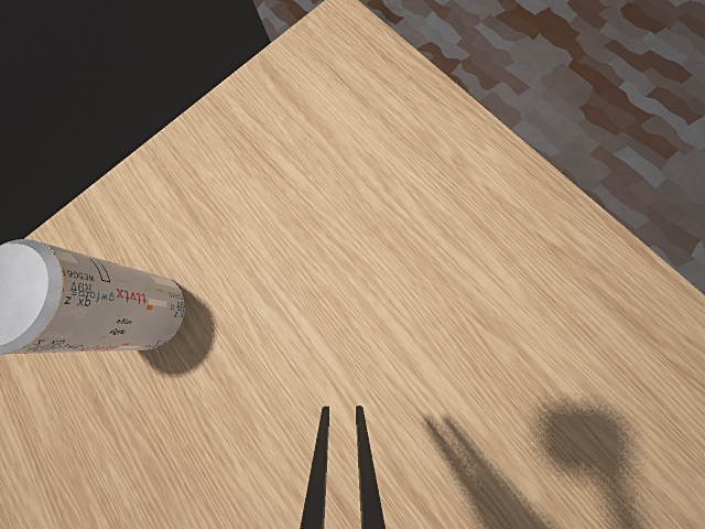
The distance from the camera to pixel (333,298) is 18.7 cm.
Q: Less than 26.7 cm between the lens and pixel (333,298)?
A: yes
